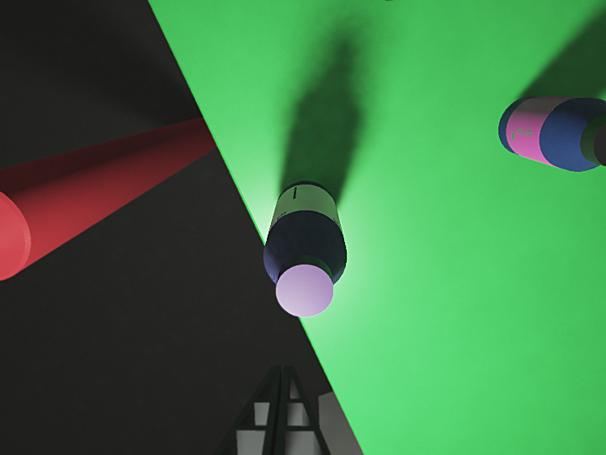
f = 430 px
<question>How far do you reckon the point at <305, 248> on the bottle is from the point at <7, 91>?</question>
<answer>131.6 cm</answer>
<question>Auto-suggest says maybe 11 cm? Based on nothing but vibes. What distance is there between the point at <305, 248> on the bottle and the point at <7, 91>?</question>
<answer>131.6 cm</answer>
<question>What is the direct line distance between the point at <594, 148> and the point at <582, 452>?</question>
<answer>36.6 cm</answer>
